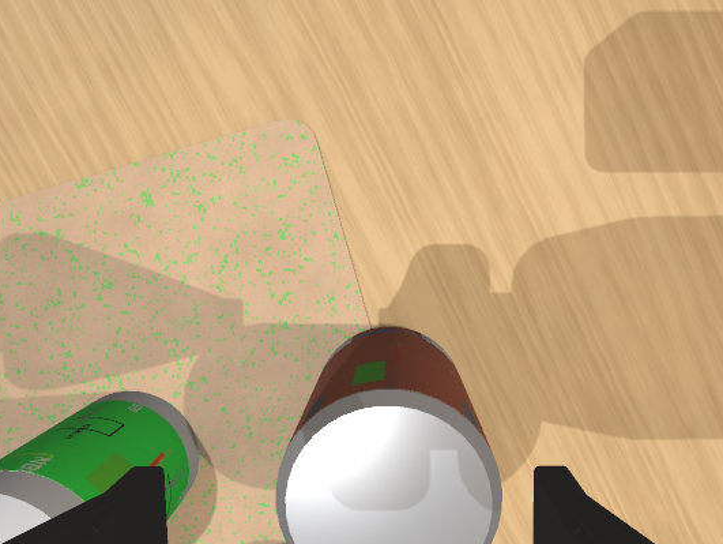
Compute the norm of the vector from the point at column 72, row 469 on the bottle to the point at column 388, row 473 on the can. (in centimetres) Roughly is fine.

Roughly 12 cm.

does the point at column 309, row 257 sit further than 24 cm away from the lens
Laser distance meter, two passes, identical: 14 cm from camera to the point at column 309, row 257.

Nope.

